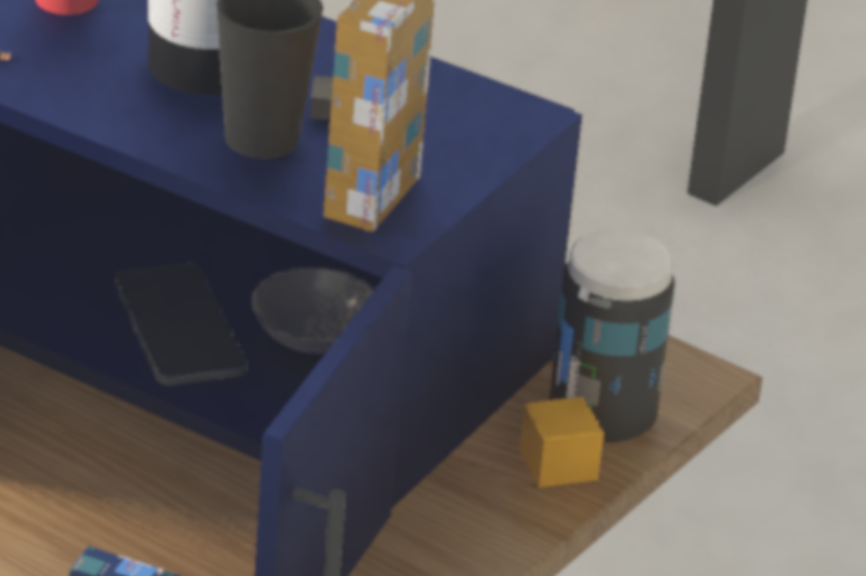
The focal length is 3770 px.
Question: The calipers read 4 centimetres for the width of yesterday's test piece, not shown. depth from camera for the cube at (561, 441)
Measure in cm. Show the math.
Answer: Actual size: about 6.4 cm
Endpoints: (519, 447), (603, 436)
Size in the image = sqrt((603 - 519)^2 + (447 - 436)^2) = 85 px
Distance = focal length * actual size / size in the image = 3770 * 6.4 / 85 = 283.9 cm
